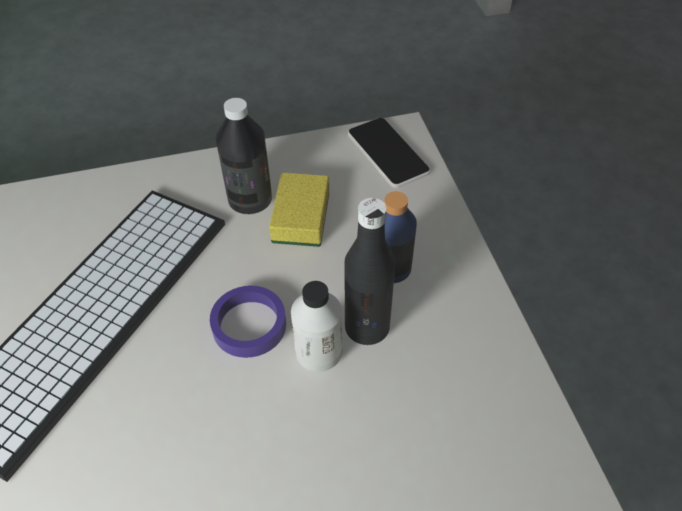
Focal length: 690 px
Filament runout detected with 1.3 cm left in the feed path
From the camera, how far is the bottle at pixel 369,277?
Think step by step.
Actual span: about 5.7 cm
Opposite edges: (344, 271), (394, 271)
Span in pixels = 394 - 344 = 50 px
Depth = focal length * actual span / span in pixels = 690 * 5.7 / 50 = 78.7 cm
